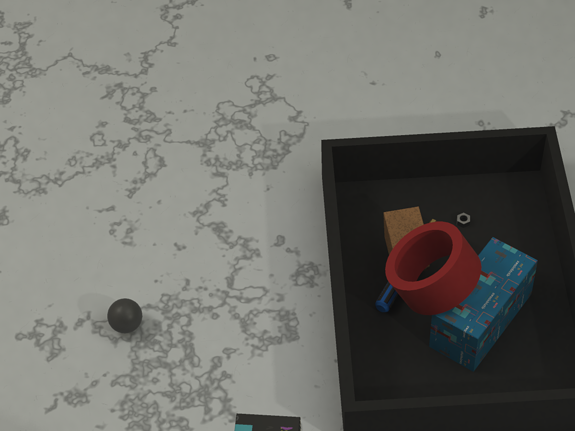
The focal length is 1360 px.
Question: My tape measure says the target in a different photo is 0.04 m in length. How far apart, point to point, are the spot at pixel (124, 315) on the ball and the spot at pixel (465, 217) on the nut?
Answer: 0.45 m.

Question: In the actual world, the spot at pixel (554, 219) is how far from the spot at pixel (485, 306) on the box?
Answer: 0.2 m.

